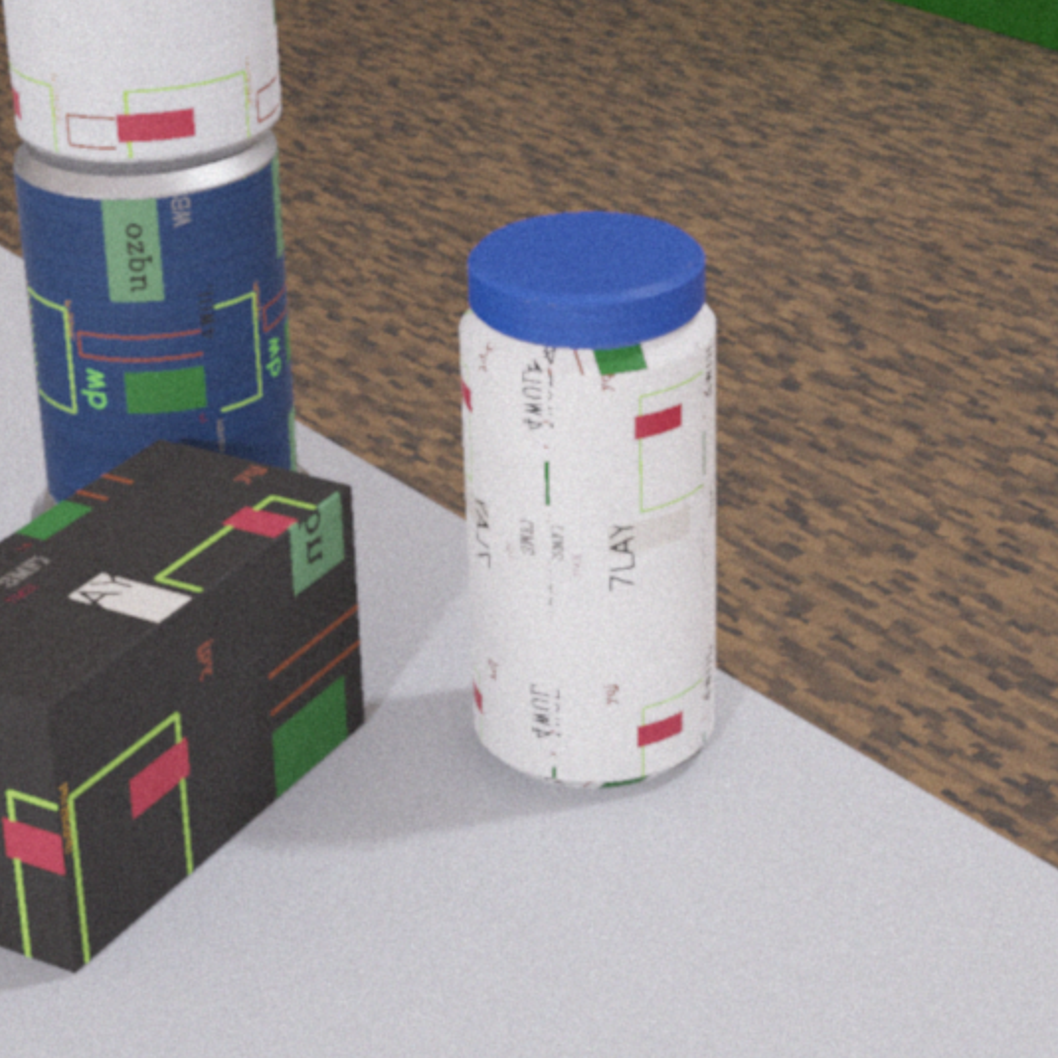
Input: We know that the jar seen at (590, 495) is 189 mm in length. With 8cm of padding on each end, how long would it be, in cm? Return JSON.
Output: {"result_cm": 34.9}
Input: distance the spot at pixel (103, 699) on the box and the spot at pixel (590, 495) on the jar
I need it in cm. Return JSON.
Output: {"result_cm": 16.3}
